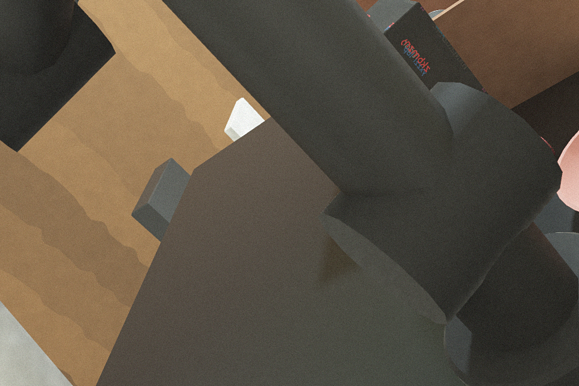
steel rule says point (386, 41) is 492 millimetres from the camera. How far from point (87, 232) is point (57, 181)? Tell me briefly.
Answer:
Straight line: 335 millimetres.
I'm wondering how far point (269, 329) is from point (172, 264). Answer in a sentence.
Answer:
It comes to 460 millimetres.
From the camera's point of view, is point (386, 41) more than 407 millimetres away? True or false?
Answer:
True
